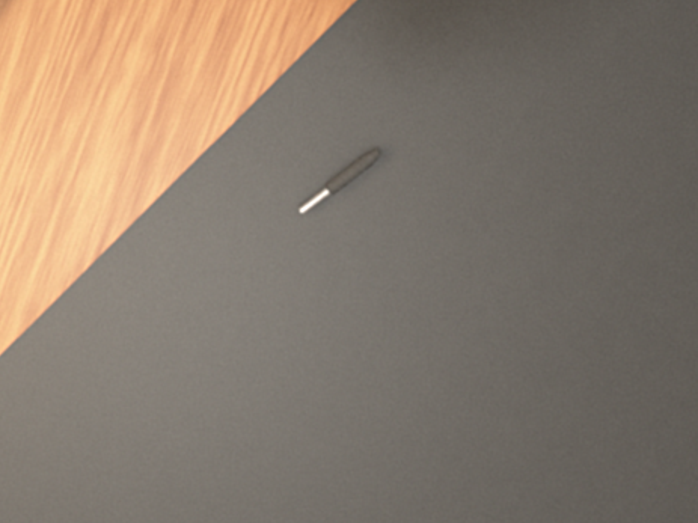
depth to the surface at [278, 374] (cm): 42
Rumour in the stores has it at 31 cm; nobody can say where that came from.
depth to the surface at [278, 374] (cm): 42
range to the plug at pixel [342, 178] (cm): 40
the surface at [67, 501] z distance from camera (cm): 43
